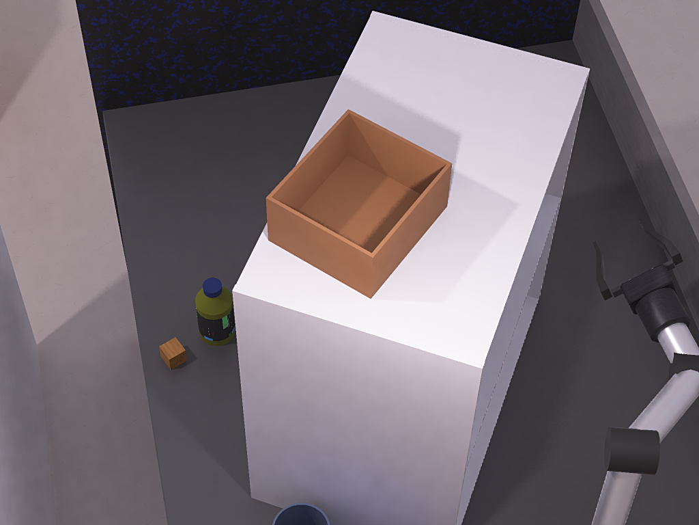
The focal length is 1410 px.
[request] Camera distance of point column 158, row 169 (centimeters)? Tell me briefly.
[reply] Depth: 252 cm.
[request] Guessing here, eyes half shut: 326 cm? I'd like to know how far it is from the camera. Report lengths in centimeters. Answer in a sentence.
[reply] Point column 158, row 169 sits about 252 cm away.
